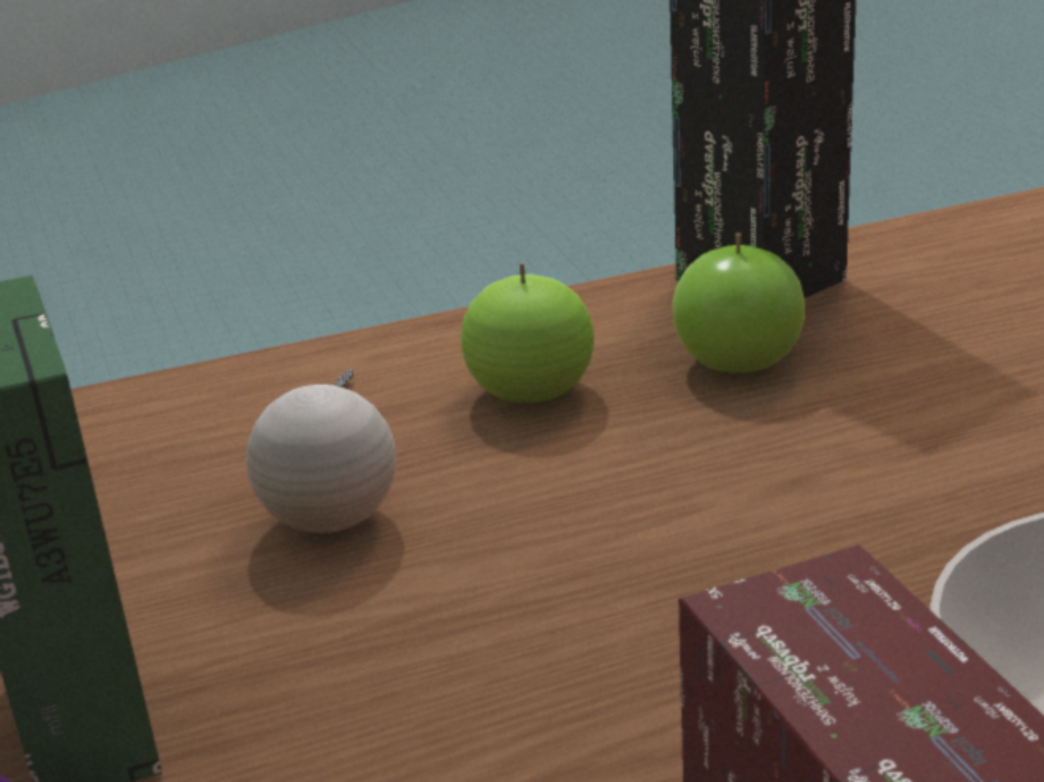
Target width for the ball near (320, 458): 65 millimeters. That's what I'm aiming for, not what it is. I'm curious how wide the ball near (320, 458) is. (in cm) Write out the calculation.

Distance from the camera ≈ 70.2 cm
Edges: (246, 459), (395, 459)
Span in pixels = 395 − 246 = 149 px
Focal length ≈ 1640 px
True span = distance from the camera × span in pixels ÷ focal length = 70.2 × 149 ÷ 1640 = 6.4 cm
